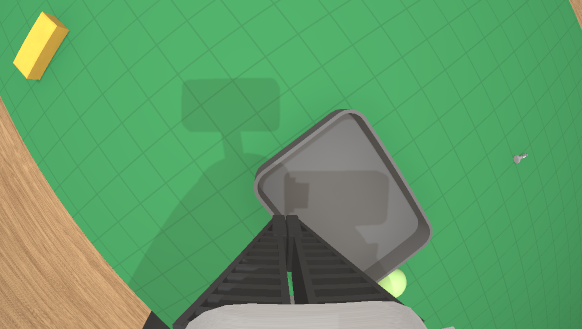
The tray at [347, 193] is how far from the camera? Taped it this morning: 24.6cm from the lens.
24.6cm
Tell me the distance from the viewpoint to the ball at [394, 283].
23.9cm
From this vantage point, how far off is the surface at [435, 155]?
25cm
